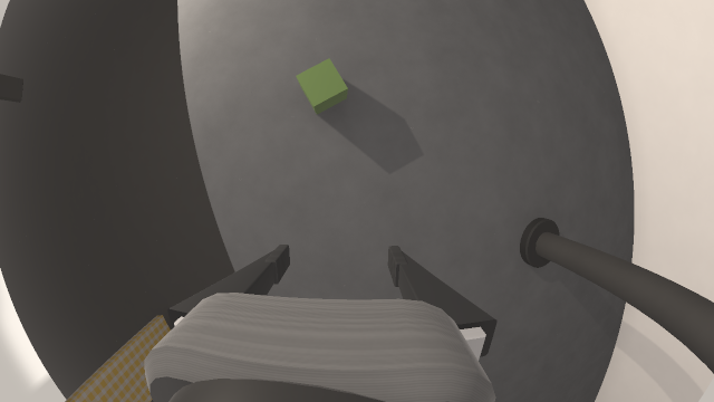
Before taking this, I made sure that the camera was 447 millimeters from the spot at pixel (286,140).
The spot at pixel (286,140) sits 447 millimeters from the camera.
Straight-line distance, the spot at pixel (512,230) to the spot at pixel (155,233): 1865 millimeters.
